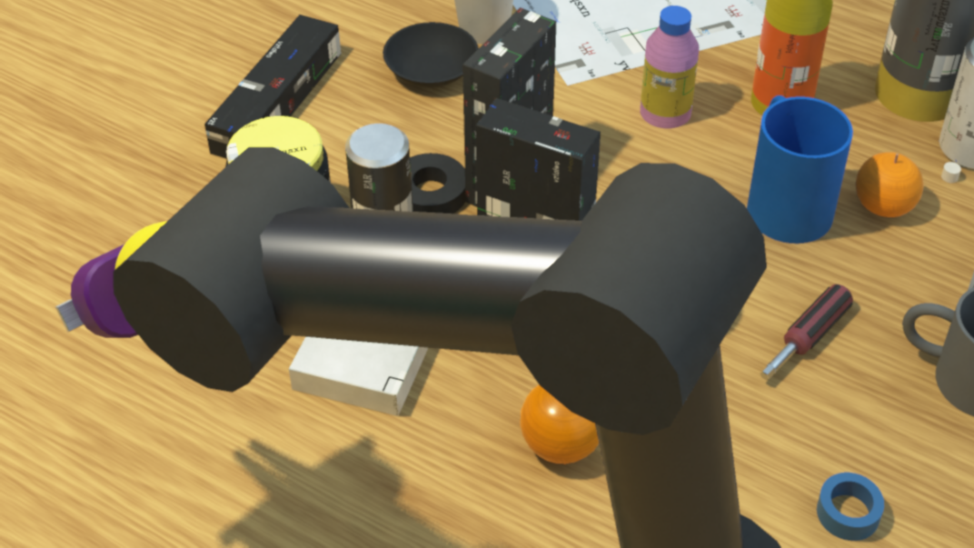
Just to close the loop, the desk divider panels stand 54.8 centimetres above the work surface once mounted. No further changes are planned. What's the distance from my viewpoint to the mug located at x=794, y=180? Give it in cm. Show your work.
True size ~ 7.8 cm
Opposite edges: (754, 162), (842, 178)
Size in pixels = sqrt((842 - 754)**2 + (178 - 162)**2) = 89 px
Focal length ~ 1410 px
Depth = focal length * true size / size in pixels = 1410 * 7.8 / 89 = 123.6 cm
